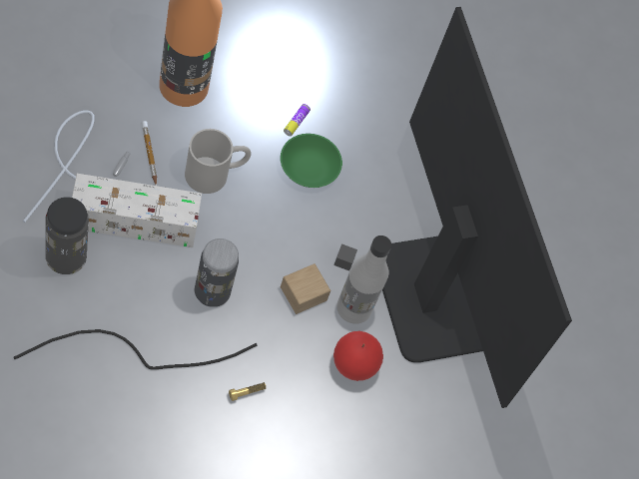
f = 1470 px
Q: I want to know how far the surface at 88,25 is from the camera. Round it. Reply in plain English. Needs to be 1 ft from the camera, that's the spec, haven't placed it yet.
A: About 9 ft.
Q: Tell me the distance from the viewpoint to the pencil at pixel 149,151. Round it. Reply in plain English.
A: Around 8 ft.
